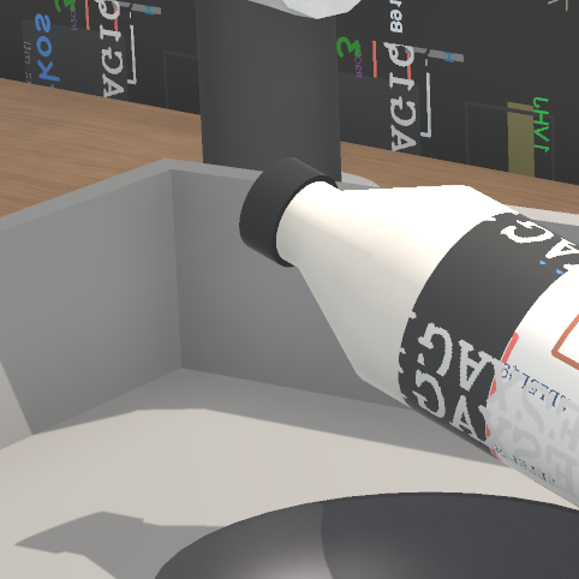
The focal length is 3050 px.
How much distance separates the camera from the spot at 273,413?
101.9 centimeters

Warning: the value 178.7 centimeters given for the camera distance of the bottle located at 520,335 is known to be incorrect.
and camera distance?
82.3 centimeters

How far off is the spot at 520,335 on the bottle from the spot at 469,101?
52.1 centimeters

